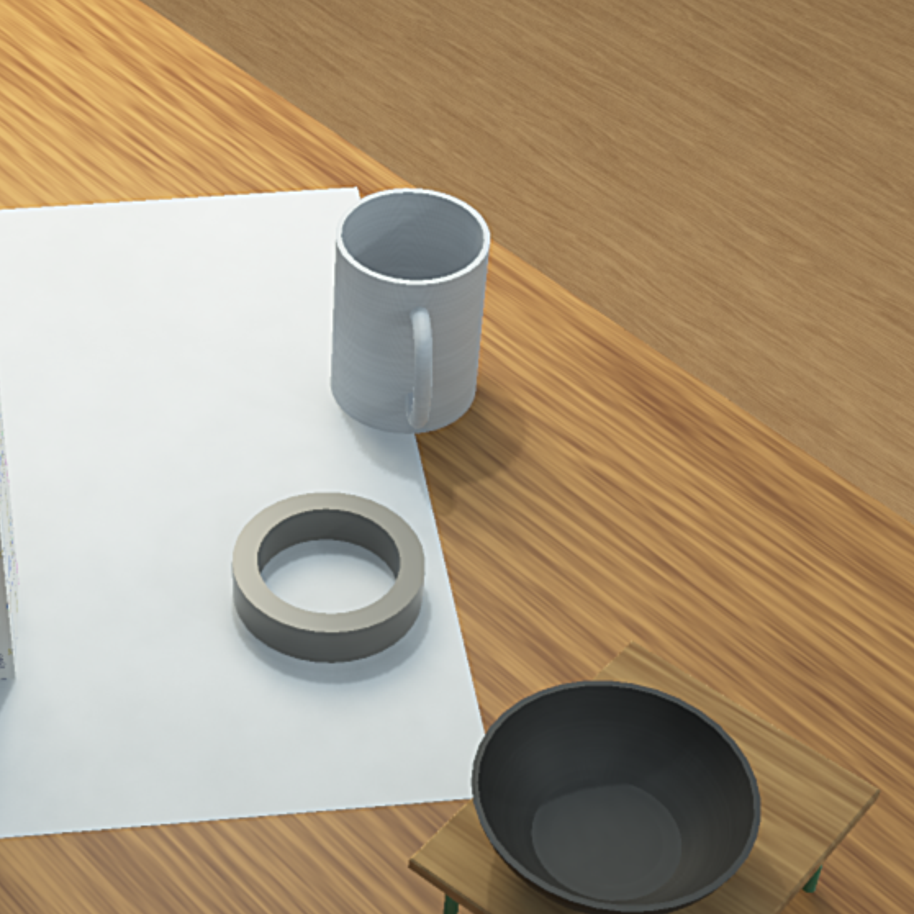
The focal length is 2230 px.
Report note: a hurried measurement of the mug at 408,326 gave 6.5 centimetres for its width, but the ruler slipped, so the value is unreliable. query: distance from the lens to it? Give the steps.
Real size ≈ 8.3 cm
Edge pixels: (333, 306), (482, 315)
Size in pixels = √((482 − 333)² + (315 − 306)²) = 149 px
Depth = focal length × real size / size in pixels = 2230 × 8.3 / 149 = 124.2 cm
